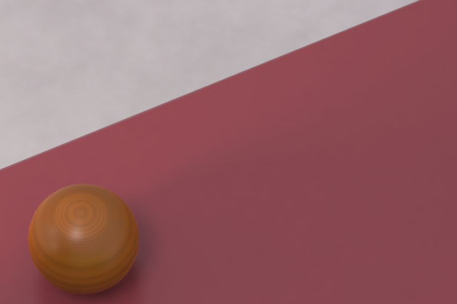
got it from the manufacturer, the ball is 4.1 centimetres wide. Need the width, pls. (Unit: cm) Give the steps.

True size ≈ 4.1 cm (your figure)
So the width is 4.1 cm.
